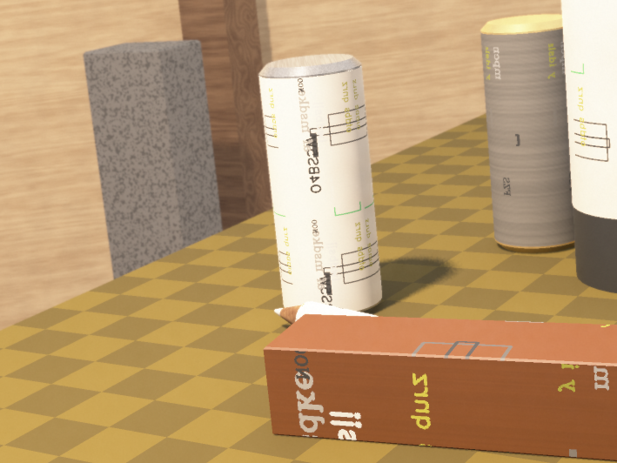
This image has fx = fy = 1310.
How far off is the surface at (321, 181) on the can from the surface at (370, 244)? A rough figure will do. 5 centimetres.
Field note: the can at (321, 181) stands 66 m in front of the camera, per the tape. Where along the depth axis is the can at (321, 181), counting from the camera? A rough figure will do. About 66 centimetres, going by the photo. Is 66 m a typo?
